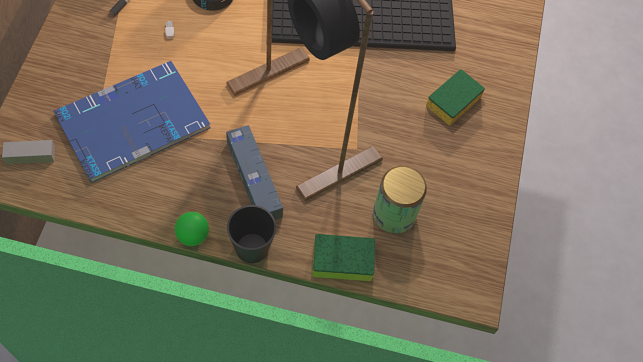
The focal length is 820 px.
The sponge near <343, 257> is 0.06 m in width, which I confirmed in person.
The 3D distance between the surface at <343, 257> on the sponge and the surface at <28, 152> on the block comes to 0.48 m.
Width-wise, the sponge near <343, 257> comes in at 0.06 m.
